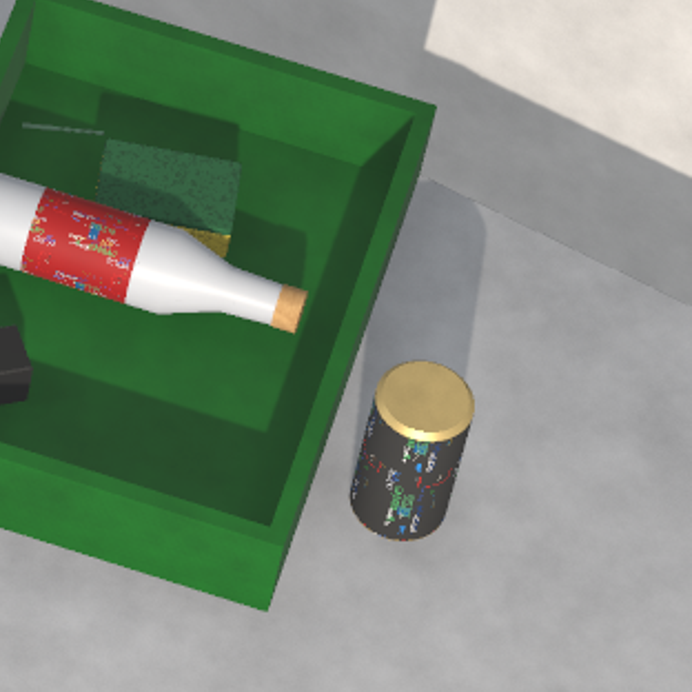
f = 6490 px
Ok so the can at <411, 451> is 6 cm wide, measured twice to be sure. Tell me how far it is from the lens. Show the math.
True size = 6.0 cm (from the question)
Edges: (364, 438), (458, 464)
Size in pixels = √((458 − 364)² + (464 − 438)²) = 98 px
Distance from the camera = focal length × true size / size in pixels = 6490 × 6.0 / 98 = 397.3 cm
